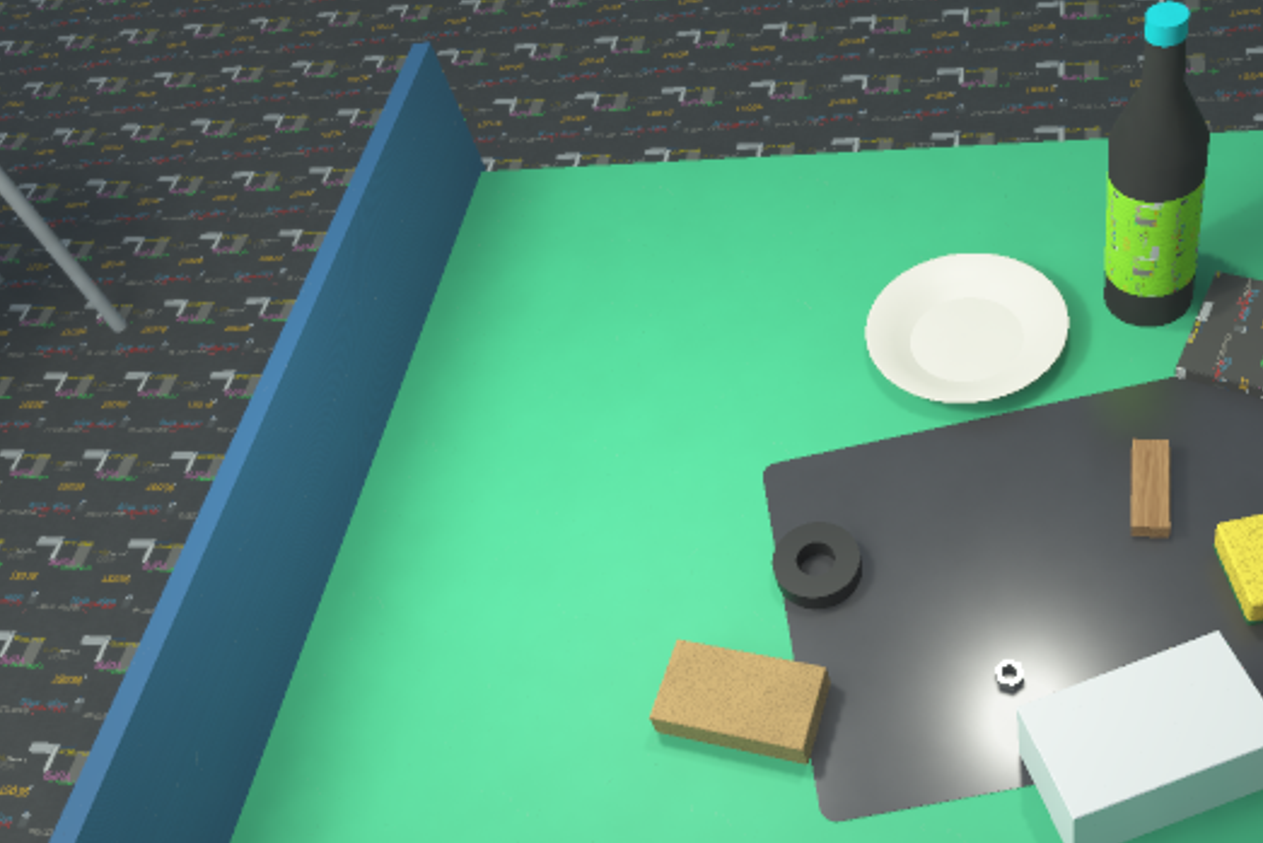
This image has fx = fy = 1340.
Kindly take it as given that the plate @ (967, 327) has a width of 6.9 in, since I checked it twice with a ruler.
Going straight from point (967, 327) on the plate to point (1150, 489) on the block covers 9.5 in.
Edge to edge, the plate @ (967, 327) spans 6.9 in.
